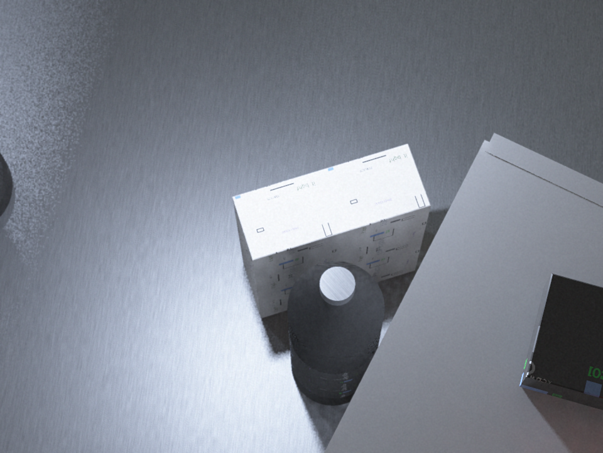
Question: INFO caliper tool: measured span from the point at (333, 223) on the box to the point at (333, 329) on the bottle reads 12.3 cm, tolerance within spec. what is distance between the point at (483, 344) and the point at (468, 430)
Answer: 5.5 cm

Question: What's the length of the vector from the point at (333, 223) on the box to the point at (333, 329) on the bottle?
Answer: 12.3 cm

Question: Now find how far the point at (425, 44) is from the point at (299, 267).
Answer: 36.8 cm

